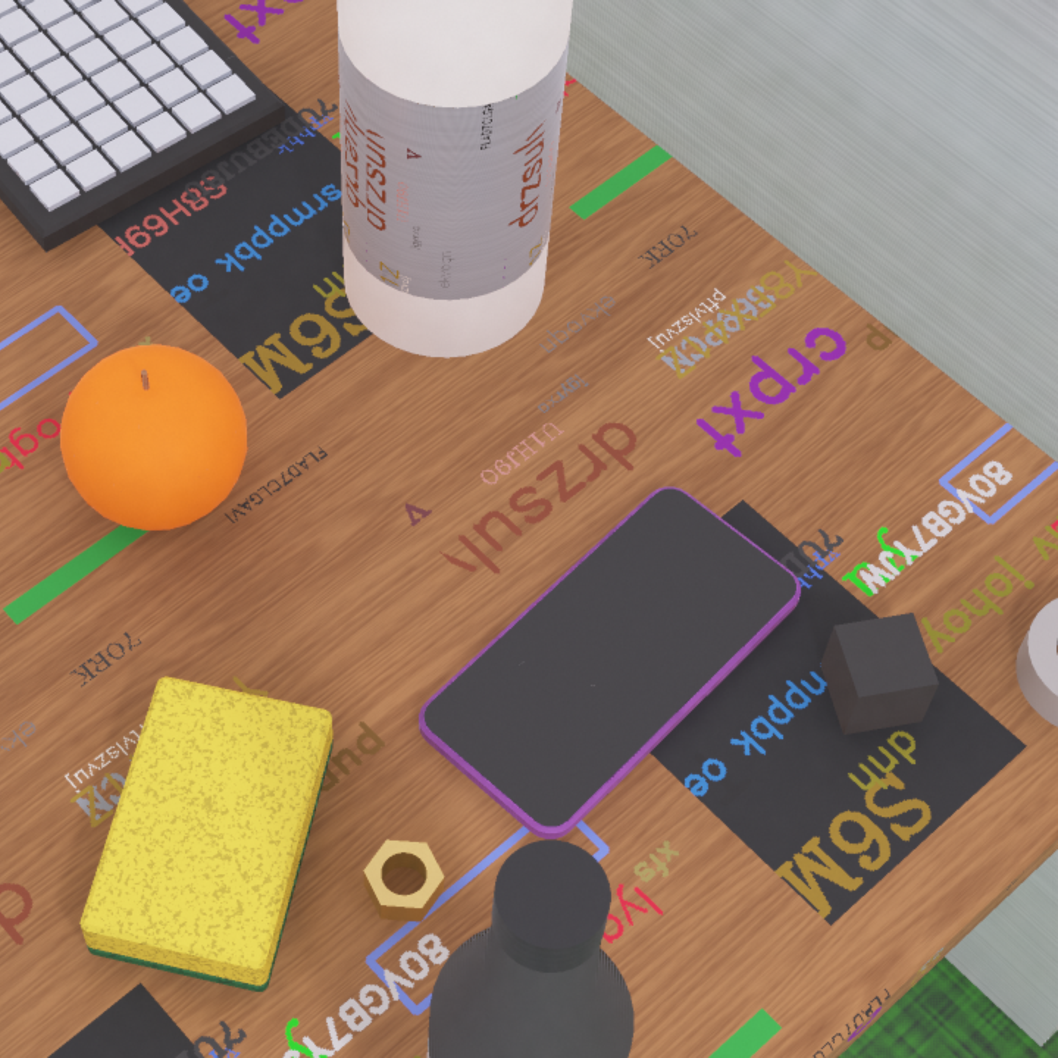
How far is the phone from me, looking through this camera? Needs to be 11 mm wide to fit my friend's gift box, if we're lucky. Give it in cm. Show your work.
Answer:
Physical size ≈ 7.5 cm
Edge pixels: (544, 592), (676, 724)
Size in the image = √((676 − 544)² + (724 − 592)²) = 187 px
Focal length ≈ 2190 px
Distance from the camera = focal length × physical size / size in the image = 2190 × 7.5 / 187 = 87.8 cm
